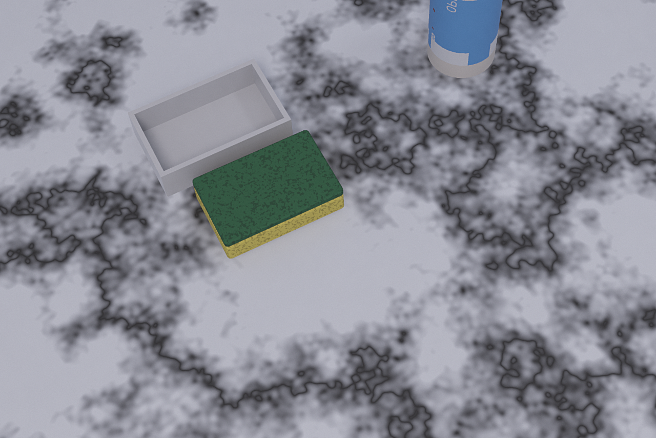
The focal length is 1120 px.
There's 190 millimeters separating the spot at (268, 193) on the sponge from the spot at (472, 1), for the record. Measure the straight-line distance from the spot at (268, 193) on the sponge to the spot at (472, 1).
190 millimeters.
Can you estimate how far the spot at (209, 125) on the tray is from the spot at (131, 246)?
109 millimeters.
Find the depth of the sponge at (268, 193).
764 millimeters.
